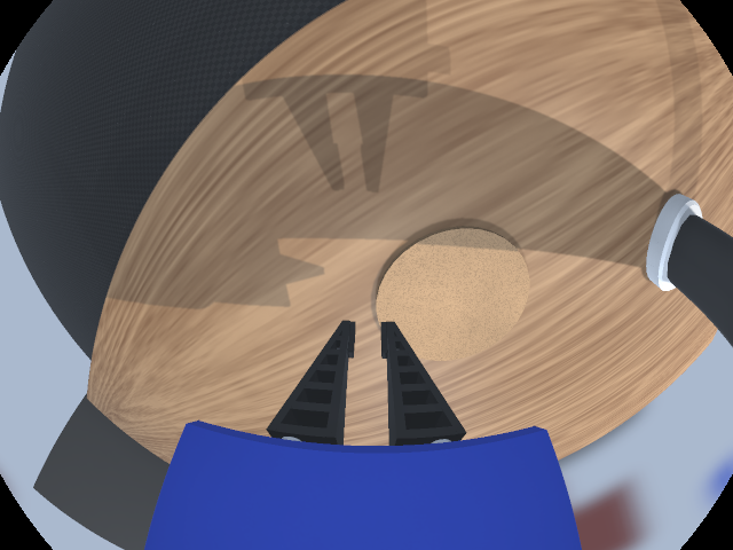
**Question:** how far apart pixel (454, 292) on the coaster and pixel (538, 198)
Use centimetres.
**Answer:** about 7.6 cm

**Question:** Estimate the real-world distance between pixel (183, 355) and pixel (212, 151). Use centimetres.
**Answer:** about 20.3 cm

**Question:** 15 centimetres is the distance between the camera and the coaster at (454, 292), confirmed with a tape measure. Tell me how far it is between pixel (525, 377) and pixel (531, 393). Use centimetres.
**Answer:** about 3.9 cm

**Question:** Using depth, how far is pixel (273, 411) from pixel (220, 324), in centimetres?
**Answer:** about 12.6 cm

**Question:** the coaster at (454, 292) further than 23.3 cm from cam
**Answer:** nope

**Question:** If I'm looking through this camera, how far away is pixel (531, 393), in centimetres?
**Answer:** about 21.2 cm

